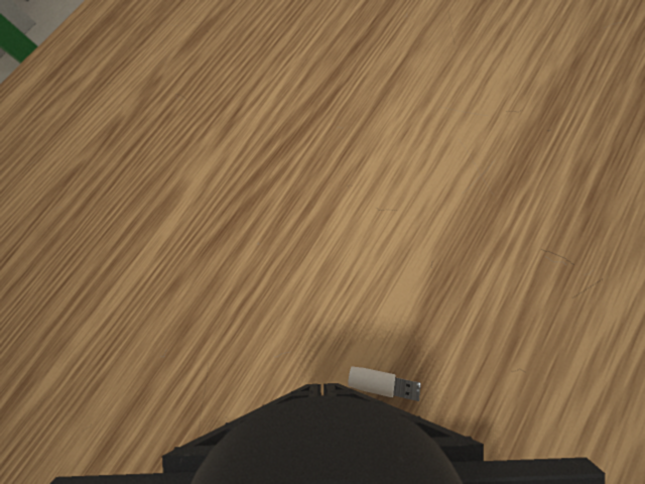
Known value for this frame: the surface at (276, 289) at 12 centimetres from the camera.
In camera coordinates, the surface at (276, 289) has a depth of 12 centimetres.
